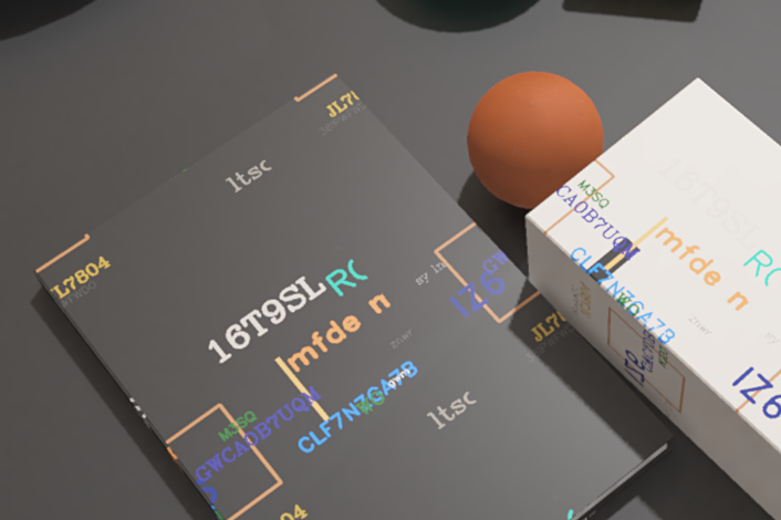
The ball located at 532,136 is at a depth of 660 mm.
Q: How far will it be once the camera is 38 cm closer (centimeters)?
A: 28 cm
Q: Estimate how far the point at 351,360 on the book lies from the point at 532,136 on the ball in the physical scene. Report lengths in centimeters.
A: 11.5 cm
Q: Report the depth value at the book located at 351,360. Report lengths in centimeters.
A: 65.6 cm
